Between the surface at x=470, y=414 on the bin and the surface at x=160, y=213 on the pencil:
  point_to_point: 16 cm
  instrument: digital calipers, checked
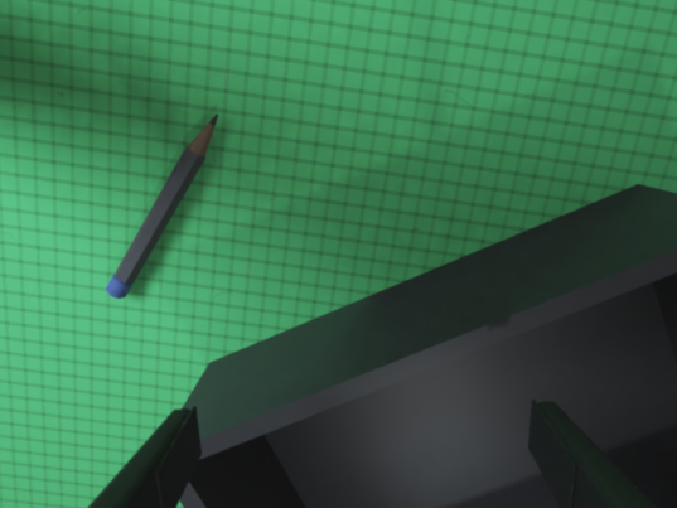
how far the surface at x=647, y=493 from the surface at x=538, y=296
15.9 cm
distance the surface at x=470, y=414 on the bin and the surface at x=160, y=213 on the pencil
It comes to 16 cm.
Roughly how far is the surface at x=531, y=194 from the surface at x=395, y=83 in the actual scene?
It comes to 7.1 cm.
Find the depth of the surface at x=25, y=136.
19.7 cm.
